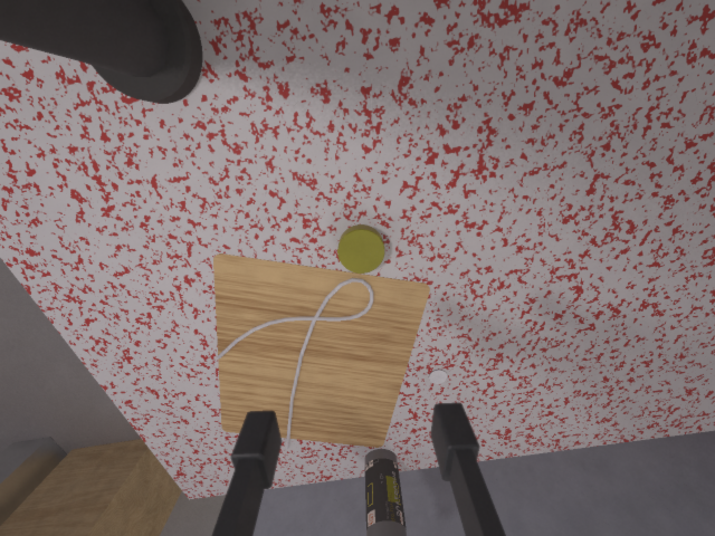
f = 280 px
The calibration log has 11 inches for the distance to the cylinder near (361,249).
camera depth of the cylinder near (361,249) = 11 inches.
